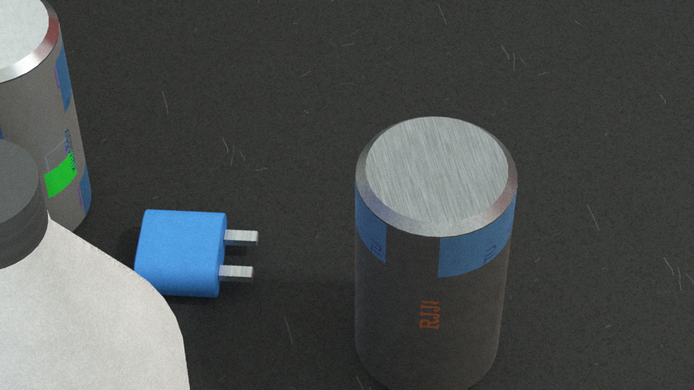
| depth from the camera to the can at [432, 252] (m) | 0.623 |
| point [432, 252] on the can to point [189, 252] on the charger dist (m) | 0.156 |
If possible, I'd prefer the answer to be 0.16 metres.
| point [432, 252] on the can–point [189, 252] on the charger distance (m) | 0.156 |
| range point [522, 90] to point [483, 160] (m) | 0.206 |
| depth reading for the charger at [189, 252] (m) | 0.735 |
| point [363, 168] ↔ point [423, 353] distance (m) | 0.093 |
